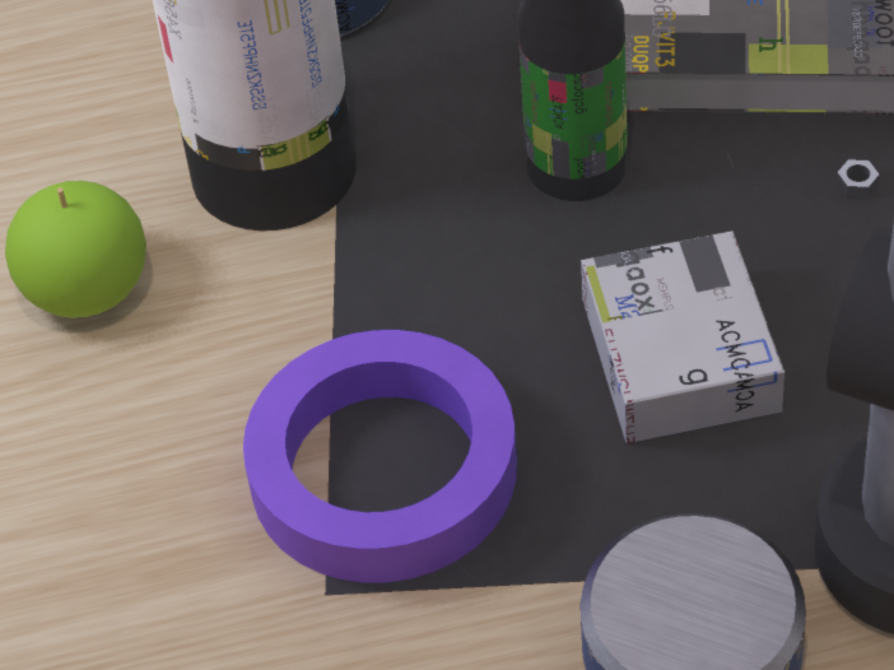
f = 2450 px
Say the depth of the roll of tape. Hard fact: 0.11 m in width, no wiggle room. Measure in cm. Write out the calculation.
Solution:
Real size = 11.0 cm (as stated)
Opposite edges: (247, 476), (514, 435)
Size in pixels = √((514 - 247)² + (476 - 435)²) = 270 px
Distance from the camera = focal length · real size / size in pixels = 2450 · 11.0 / 270 = 99.8 cm
